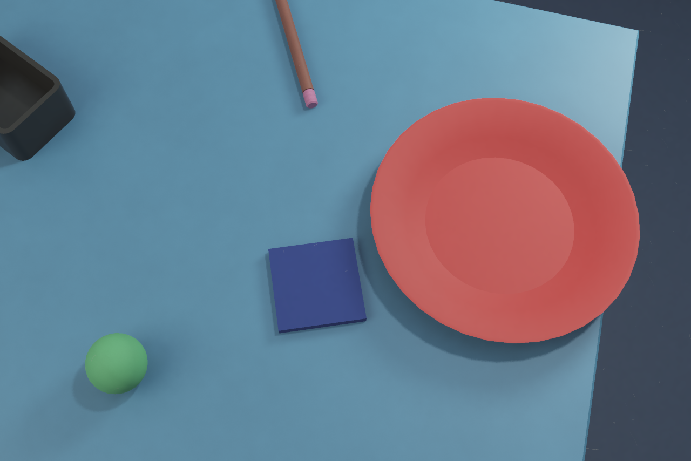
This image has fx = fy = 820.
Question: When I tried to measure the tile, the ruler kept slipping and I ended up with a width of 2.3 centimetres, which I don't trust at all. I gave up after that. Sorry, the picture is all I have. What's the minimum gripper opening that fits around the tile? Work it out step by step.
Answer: Depth ≈ 62.6 cm
Endpoints: (273, 291), (359, 279)
Span in pixels = √((359 − 273)² + (291 − 279)²) = 87 px
Physical span = depth × span in pixels ÷ focal length = 62.6 × 87 ÷ 820 = 6.6 cm
